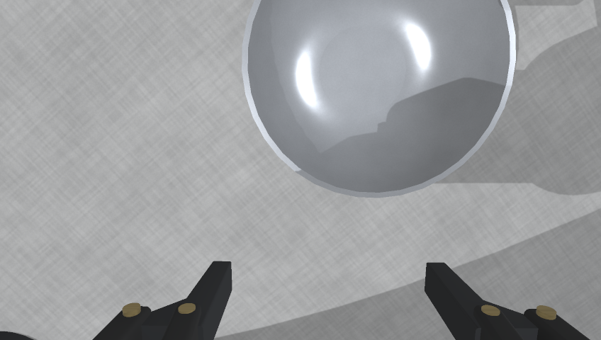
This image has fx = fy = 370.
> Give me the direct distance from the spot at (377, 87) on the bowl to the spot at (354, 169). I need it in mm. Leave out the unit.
56
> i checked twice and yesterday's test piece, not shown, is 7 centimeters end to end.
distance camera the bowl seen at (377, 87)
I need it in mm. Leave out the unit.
235
